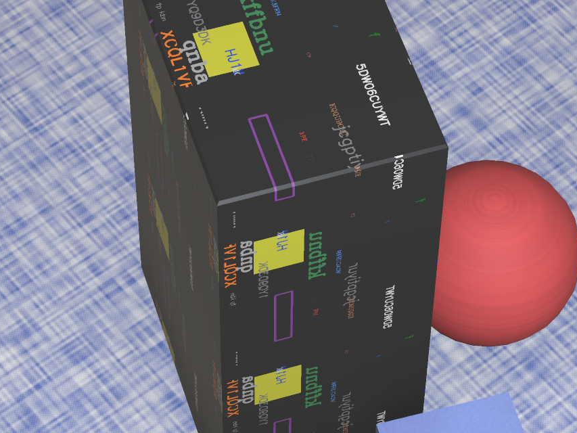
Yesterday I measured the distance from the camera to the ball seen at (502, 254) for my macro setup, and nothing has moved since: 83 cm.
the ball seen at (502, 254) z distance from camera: 83 cm.
